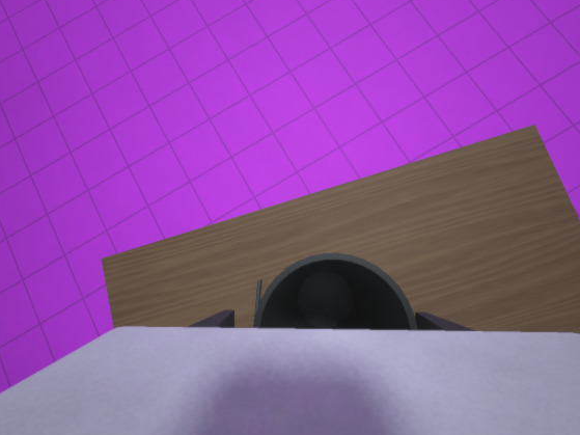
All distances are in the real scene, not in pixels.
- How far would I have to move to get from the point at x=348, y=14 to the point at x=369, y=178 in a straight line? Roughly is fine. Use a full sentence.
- Taking depth into account, the point at x=348, y=14 and the point at x=369, y=178 are 17 centimeters apart.
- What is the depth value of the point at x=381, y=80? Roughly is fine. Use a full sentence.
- The z-distance from the camera to the point at x=381, y=80 is 24 centimeters.
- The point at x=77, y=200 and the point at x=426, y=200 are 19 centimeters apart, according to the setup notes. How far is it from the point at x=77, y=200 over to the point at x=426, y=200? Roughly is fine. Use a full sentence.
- In the real scene, the point at x=77, y=200 and the point at x=426, y=200 are separated by 19 centimeters, point to point.
